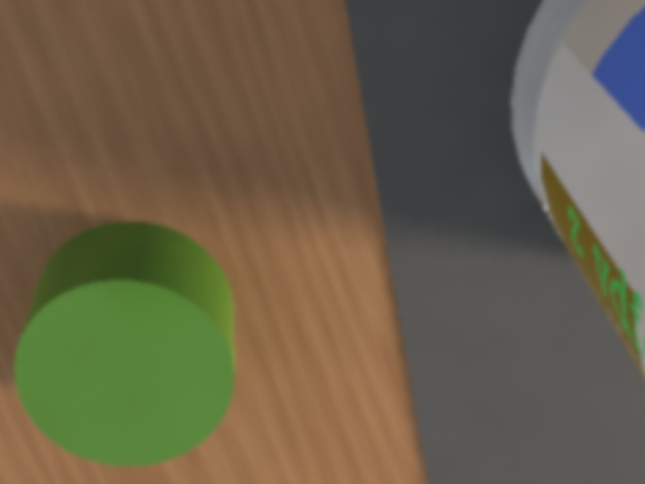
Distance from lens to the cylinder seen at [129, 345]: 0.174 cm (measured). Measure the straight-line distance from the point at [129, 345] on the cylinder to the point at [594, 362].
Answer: Roughly 0.082 m.
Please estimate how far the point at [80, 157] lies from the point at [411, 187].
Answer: Roughly 0.054 m.
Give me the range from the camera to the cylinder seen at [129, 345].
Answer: 0.174 cm can't be right. It looks like about 0.174 m.
